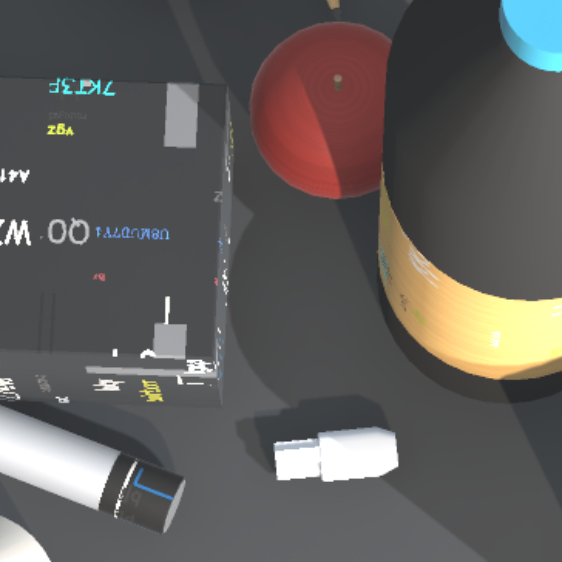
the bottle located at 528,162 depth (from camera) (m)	0.937
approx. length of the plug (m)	0.04
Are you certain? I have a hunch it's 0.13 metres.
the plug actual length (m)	0.04
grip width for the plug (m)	0.016
